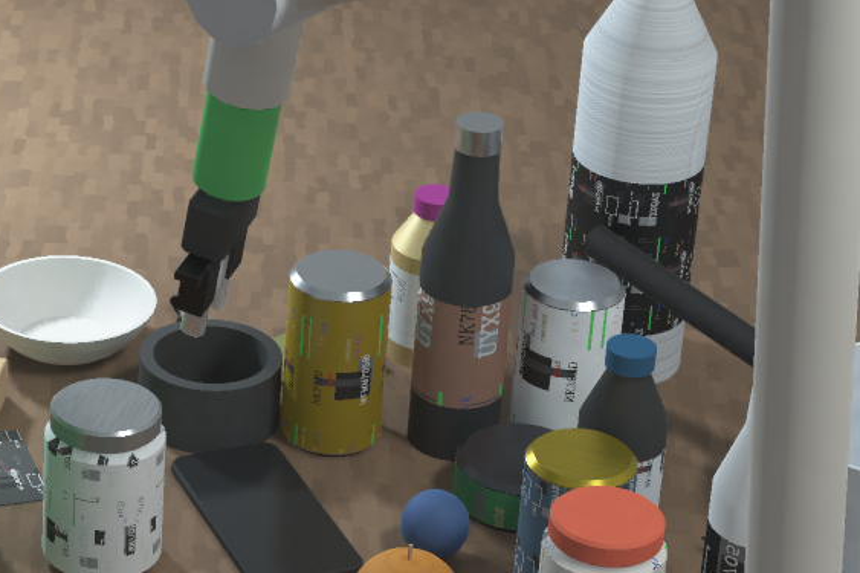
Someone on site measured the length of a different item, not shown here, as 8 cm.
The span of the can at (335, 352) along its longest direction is 13 cm.
